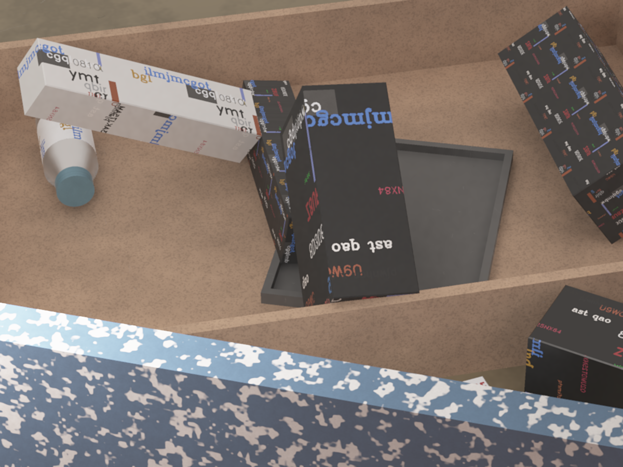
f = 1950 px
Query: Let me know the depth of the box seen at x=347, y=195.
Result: 1366 mm
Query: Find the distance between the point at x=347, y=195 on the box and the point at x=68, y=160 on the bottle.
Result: 281 mm
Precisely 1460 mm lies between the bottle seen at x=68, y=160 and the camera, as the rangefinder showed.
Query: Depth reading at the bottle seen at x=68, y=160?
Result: 1460 mm
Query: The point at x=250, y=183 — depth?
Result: 1495 mm
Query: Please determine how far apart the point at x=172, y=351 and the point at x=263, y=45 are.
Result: 915 mm
